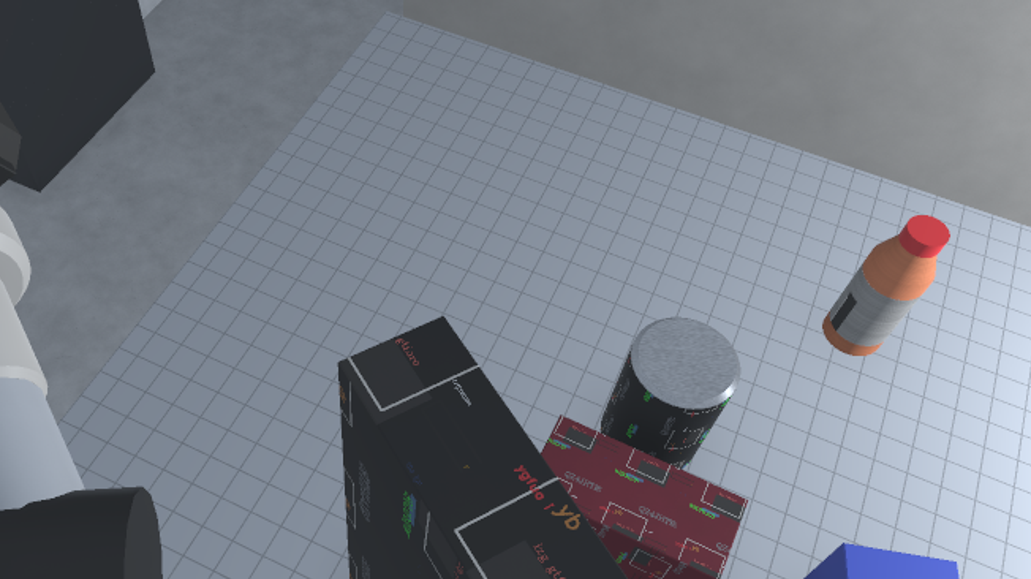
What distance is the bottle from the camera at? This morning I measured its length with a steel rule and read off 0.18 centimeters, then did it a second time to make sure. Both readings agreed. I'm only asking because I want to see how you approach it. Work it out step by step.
0.18 centimeters can't be right, so I'll go by the picture.
True size ≈ 13.0 cm
Endpoints: (837, 347), (939, 220)
Size in the image = √((939 - 837)² + (347 - 220)²) = 163 px
Focal length ≈ 940 px
Distance from the camera = focal length · true size / size in the image = 940 · 13.0 / 163 = 75.0 cm
